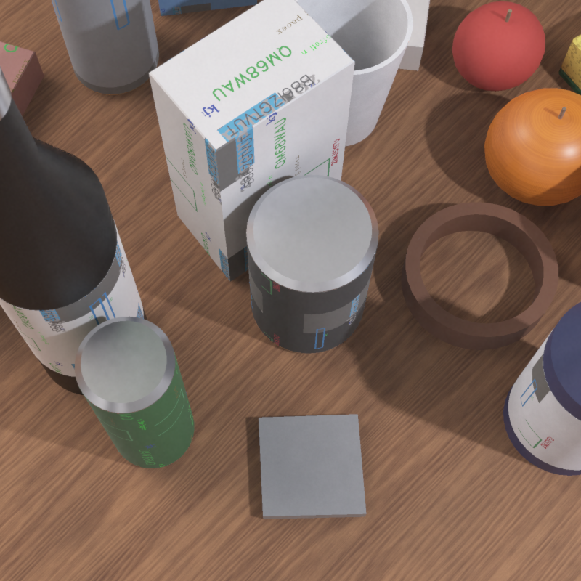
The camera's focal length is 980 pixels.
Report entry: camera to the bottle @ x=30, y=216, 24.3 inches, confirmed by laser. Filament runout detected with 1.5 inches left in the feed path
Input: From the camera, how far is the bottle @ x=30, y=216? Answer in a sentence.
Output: Along the camera's viewing axis, the bottle @ x=30, y=216 is 24.3 inches out.
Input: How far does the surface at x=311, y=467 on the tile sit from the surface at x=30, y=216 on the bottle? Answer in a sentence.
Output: From the surface at x=30, y=216 on the bottle to the surface at x=311, y=467 on the tile it is 14 inches.
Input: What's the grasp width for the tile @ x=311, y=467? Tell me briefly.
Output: The true width of the tile @ x=311, y=467 is 3.3 inches.
